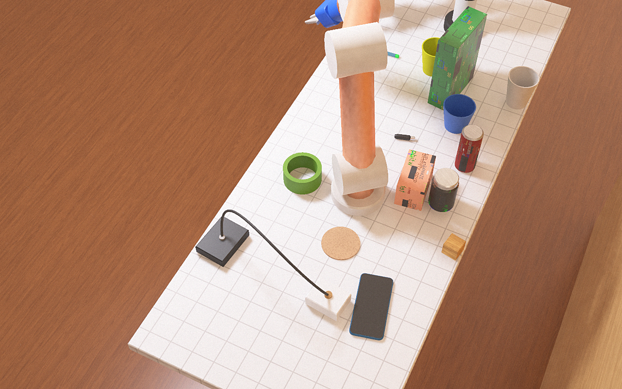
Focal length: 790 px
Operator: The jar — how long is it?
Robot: roughly 0.11 m
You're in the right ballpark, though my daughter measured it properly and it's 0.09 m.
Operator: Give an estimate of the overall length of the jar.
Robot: 0.09 m
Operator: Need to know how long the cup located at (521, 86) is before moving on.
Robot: roughly 0.09 m
